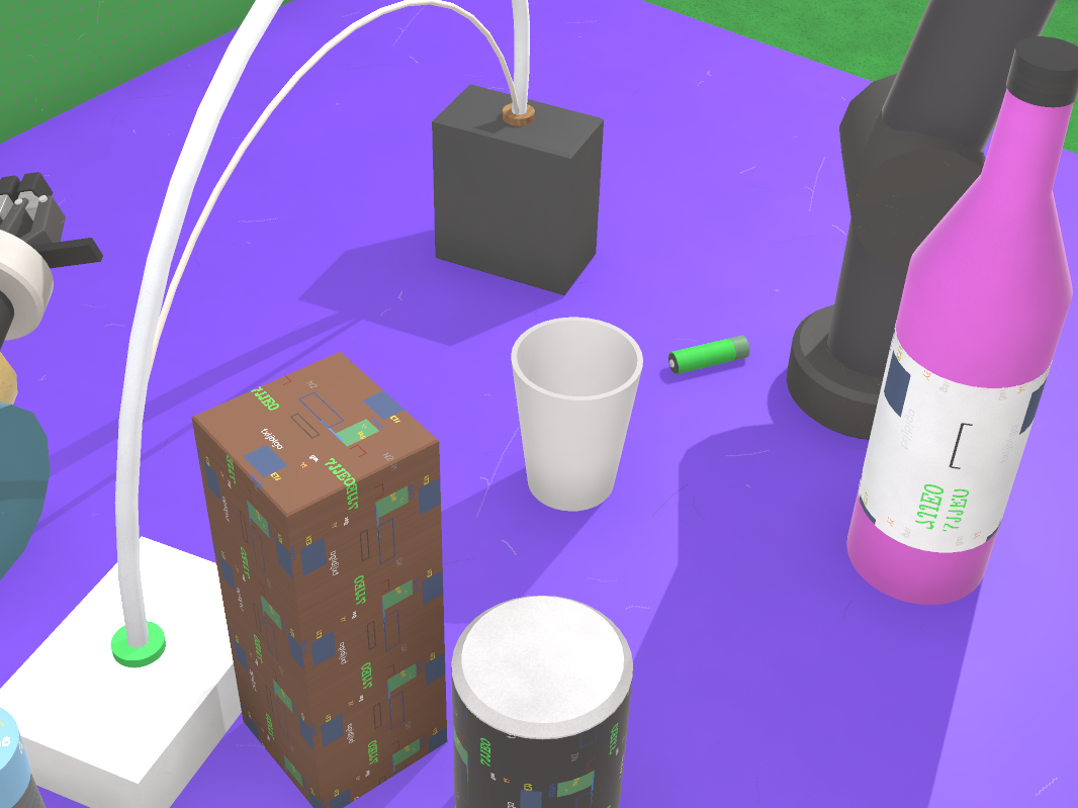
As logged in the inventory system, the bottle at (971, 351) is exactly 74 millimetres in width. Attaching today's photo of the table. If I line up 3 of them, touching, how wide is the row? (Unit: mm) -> 222 millimetres
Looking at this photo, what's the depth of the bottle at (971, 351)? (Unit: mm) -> approximately 685 millimetres
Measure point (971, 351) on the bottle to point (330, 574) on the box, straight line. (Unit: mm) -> approximately 306 millimetres
